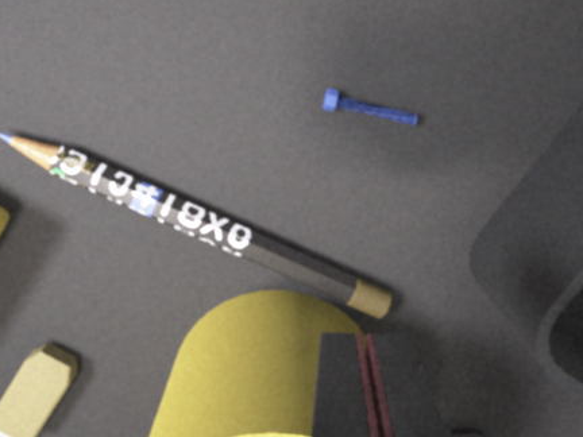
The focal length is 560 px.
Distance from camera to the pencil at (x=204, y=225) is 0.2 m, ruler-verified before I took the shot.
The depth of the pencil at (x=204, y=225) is 0.2 m.
